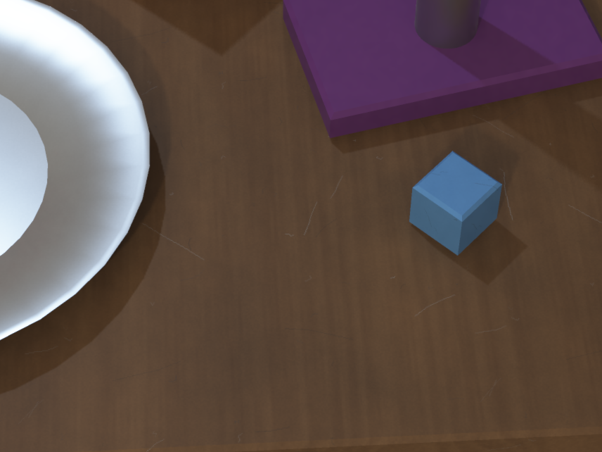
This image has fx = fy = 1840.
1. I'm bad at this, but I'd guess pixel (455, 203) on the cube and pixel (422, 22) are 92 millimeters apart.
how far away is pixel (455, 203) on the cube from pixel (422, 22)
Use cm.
9.1 cm
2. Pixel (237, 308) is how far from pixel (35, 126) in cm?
11.7 cm
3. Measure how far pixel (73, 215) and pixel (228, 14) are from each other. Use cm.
12.8 cm
